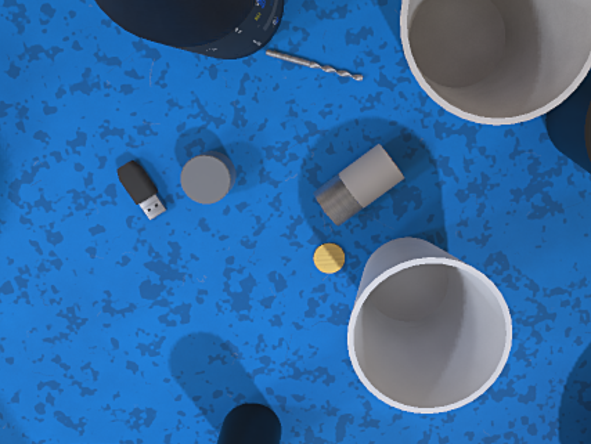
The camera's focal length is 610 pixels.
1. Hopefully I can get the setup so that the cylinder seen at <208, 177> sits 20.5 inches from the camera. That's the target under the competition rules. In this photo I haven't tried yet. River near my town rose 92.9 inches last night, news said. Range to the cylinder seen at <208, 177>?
~14.3 inches
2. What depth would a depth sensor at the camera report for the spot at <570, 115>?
~12.2 inches
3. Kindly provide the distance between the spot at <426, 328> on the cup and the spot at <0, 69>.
~11.9 inches
